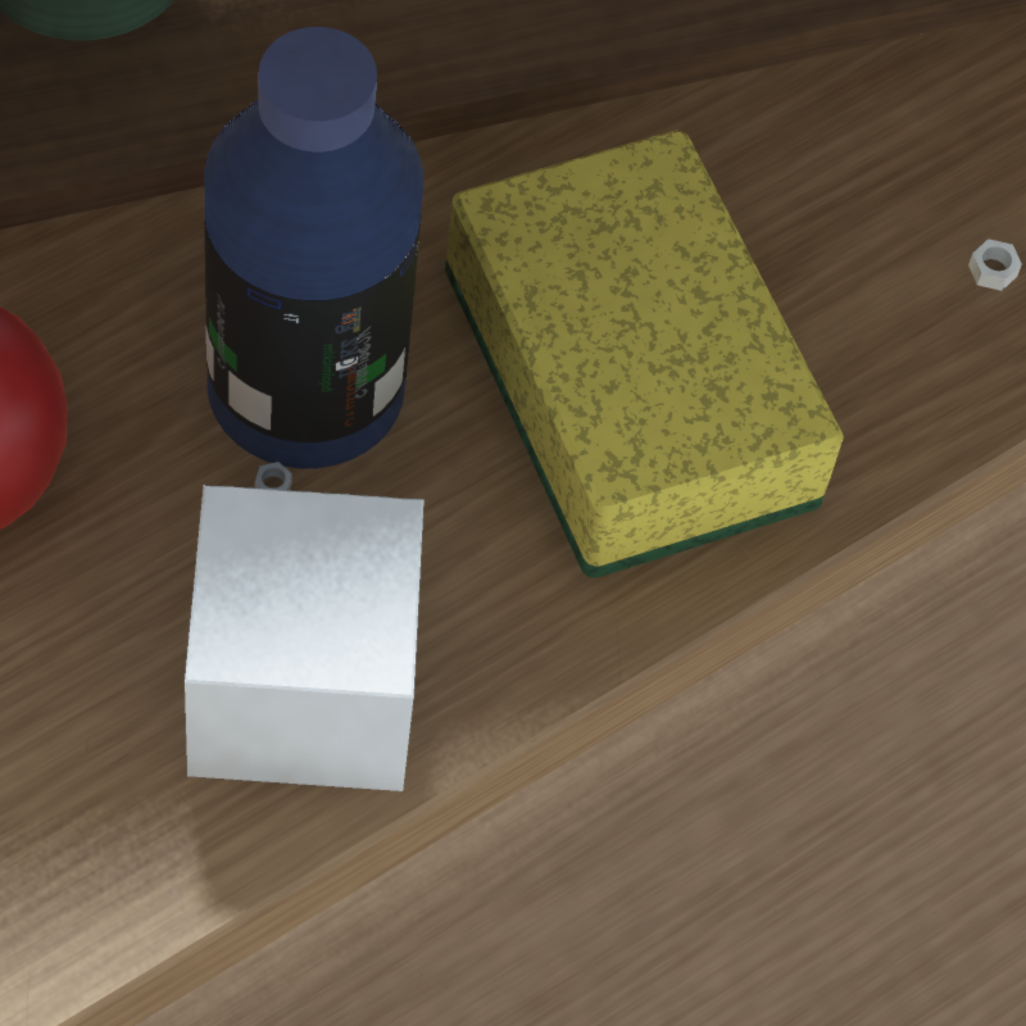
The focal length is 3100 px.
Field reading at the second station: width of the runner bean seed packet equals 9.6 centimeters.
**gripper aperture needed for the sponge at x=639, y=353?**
8.1 centimeters

